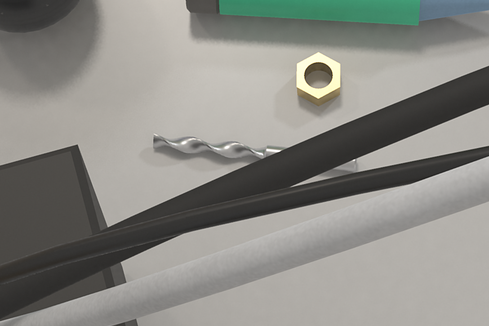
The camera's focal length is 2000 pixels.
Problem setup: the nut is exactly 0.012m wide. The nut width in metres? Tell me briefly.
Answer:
Based on your figure, 0.012m.
